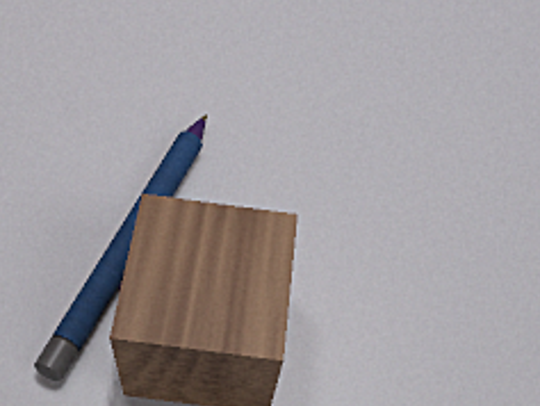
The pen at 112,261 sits 25.3 cm from the camera.
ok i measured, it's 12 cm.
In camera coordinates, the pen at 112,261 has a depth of 12 cm.
